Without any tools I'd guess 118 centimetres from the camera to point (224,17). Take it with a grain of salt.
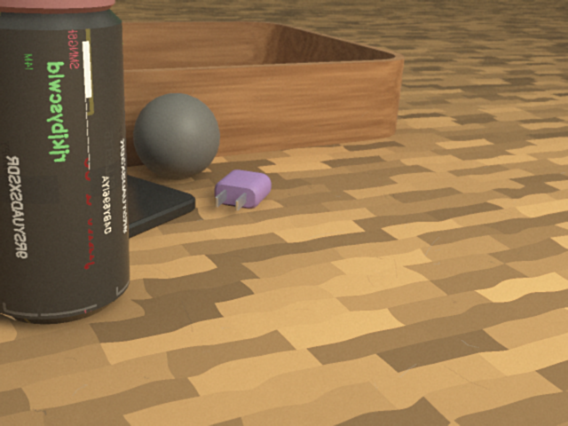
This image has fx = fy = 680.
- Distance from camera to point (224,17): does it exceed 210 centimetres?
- Nope
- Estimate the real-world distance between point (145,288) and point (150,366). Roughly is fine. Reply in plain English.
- The vector from point (145,288) to point (150,366) has a length of 6 centimetres.
